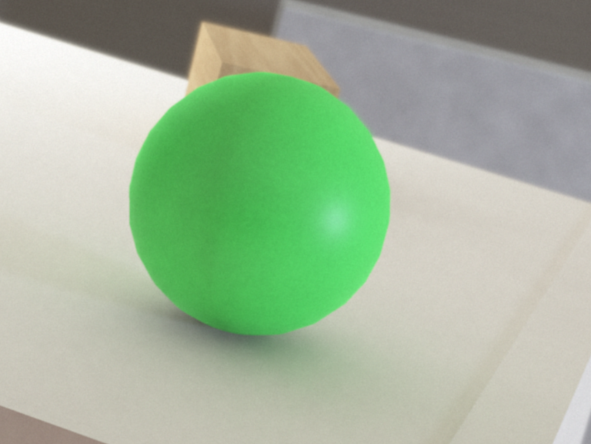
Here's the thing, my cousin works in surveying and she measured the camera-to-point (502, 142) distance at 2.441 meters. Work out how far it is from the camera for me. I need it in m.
2.441
